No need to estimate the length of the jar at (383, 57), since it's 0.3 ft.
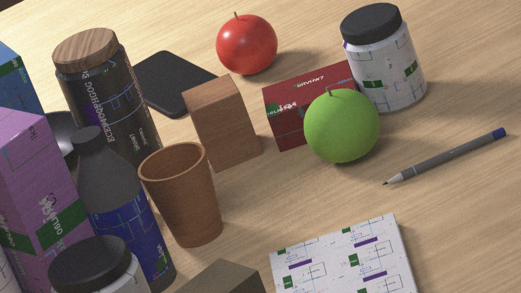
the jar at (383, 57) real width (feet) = 0.2
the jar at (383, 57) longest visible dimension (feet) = 0.3
